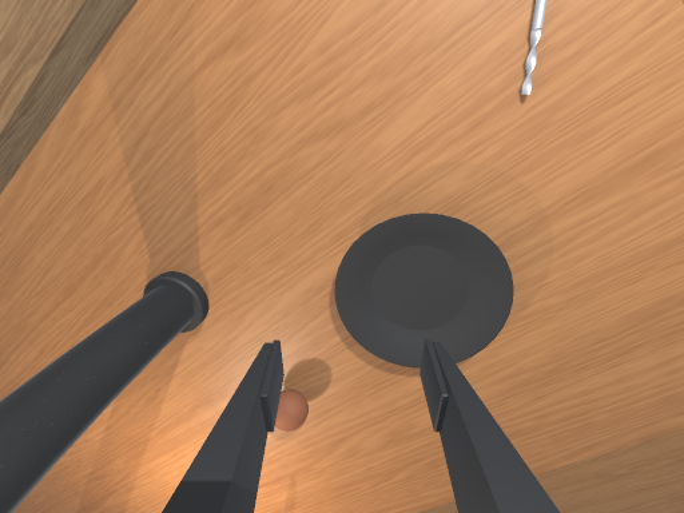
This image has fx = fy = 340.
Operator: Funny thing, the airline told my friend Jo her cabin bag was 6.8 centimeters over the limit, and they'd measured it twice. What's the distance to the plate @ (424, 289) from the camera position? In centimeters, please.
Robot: About 42.3 centimeters
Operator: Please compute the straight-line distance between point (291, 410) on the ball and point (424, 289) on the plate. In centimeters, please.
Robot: About 25.1 centimeters
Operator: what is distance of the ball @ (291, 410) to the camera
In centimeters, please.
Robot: About 47.7 centimeters
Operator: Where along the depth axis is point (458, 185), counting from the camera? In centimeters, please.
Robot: About 37.5 centimeters
